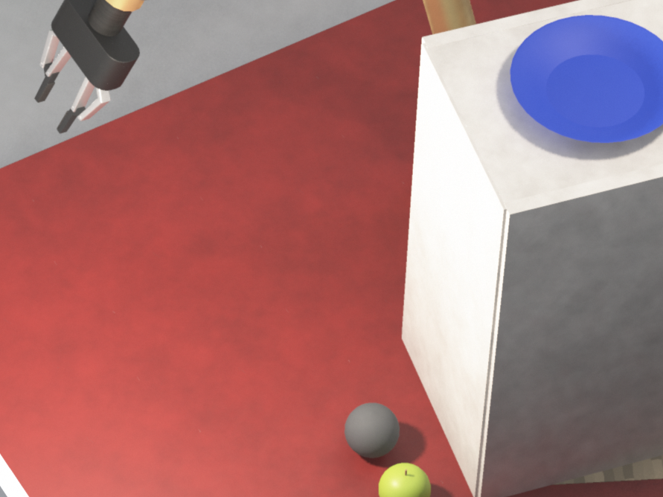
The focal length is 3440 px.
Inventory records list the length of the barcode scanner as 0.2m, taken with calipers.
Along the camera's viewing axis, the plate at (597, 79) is 3.9m out.
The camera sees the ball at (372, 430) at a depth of 4.1m.
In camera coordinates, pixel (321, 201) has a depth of 4.4m.
